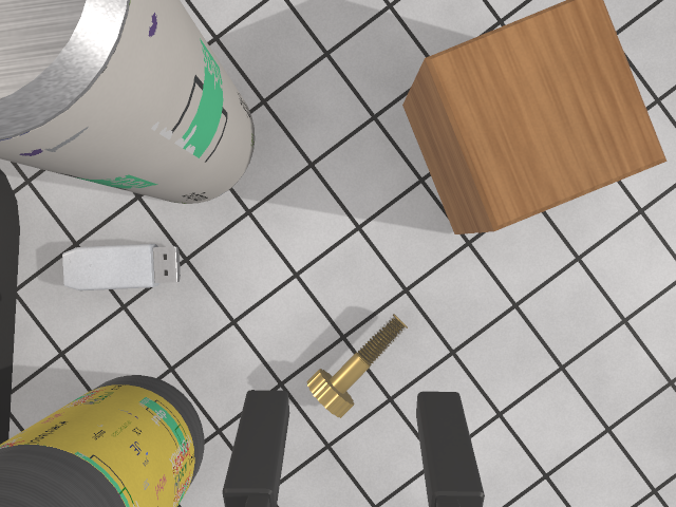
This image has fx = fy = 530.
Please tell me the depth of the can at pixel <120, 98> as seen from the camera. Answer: Roughly 9.3 cm.
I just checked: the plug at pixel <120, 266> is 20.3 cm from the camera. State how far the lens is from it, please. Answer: 20.3 cm.
